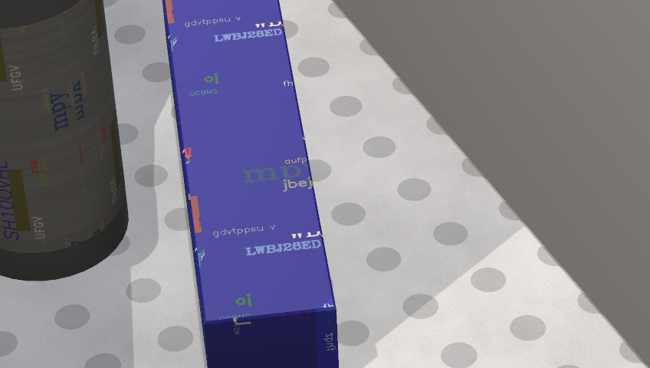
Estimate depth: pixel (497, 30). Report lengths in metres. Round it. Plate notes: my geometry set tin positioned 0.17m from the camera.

1.52m

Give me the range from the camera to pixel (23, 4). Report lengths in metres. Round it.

0.84m

